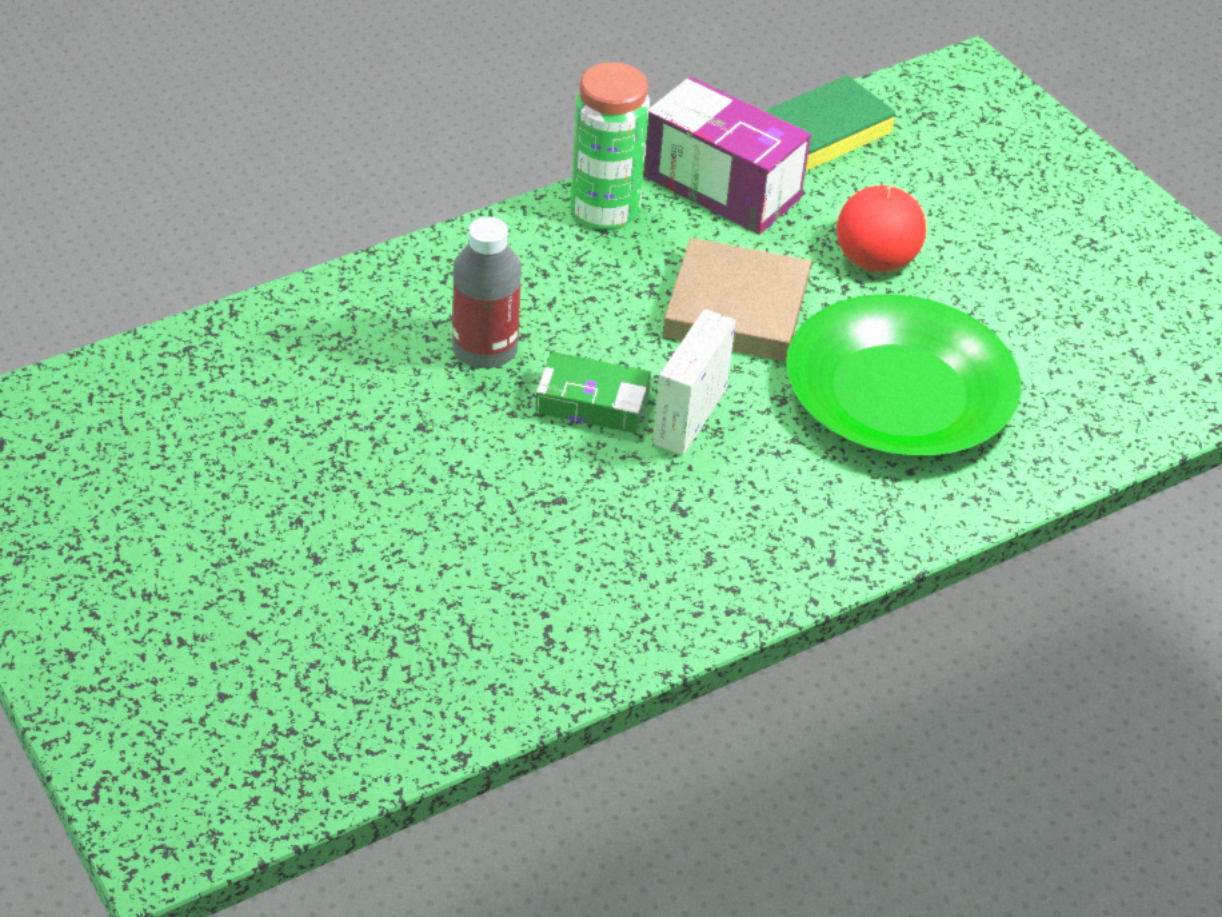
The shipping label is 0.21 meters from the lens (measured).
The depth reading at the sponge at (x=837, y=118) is 2.11 meters.
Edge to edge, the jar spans 0.06 meters.
